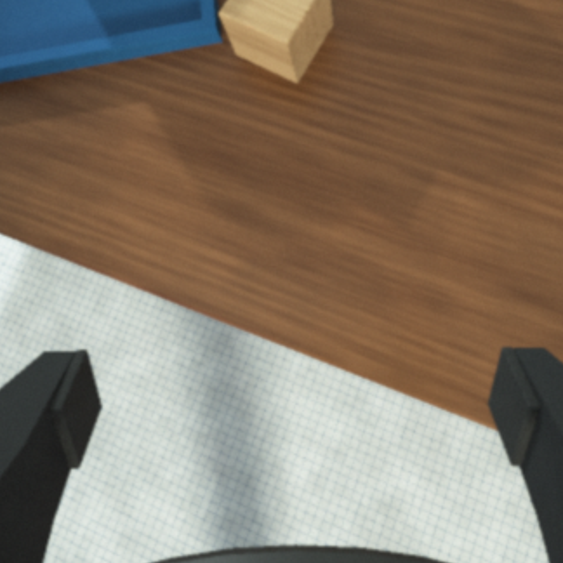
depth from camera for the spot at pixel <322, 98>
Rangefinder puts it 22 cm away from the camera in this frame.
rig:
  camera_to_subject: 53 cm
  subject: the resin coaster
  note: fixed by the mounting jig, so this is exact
22 cm

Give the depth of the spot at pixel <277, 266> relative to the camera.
21.3 cm

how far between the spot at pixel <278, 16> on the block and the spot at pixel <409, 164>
7.3 cm

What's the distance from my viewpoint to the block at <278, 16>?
19.5 cm

